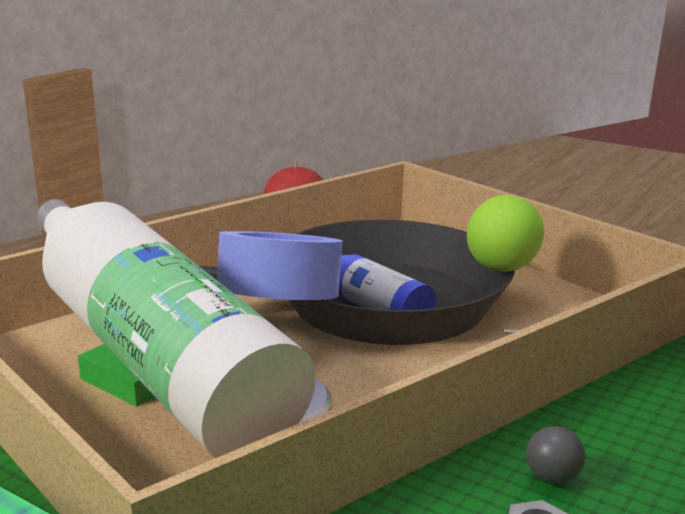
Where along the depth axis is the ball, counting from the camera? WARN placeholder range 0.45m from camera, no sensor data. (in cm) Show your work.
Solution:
True size ≈ 3.8 cm
Endpoints: (535, 434), (576, 475)
Apparent size = √((576 − 535)² + (475 − 434)²) = 58 px
Focal length ≈ 900 px
Distance = focal length × true size ÷ apparent size = 900 × 3.8 ÷ 58 = 59.0 cm
